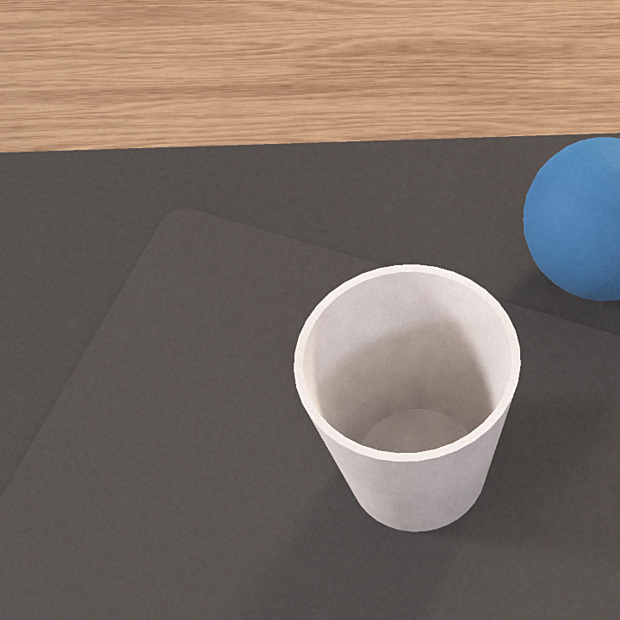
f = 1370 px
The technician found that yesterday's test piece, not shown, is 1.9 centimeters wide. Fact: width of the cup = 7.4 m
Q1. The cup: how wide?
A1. Roughly 7.4 centimeters. The 7.4 m figure must have the wrong number or unit.

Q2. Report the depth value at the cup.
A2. 53.5 centimeters

